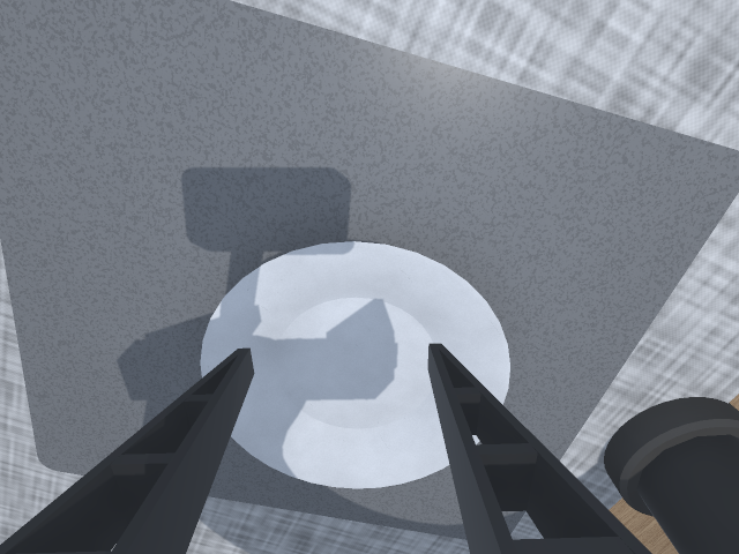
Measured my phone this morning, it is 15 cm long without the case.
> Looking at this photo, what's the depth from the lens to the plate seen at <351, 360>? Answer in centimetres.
That's 21.7 cm.
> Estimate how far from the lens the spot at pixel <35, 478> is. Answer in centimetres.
Somewhere near 26.9 cm.
